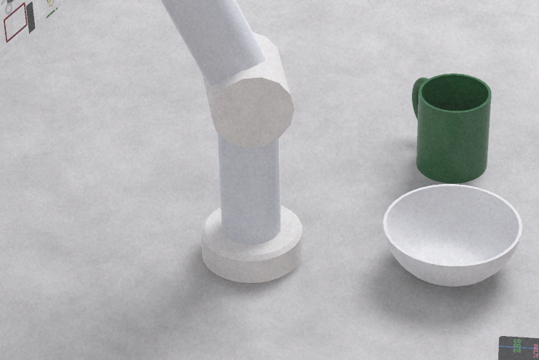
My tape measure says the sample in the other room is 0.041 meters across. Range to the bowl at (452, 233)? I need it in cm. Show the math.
Physical span ≈ 13.2 cm
Opposite edges: (385, 235), (520, 235)
Apparent span = 520 − 385 = 135 px
Focal length ≈ 1870 px
Depth = focal length × physical span ÷ apparent span = 1870 × 13.2 ÷ 135 = 182.8 cm
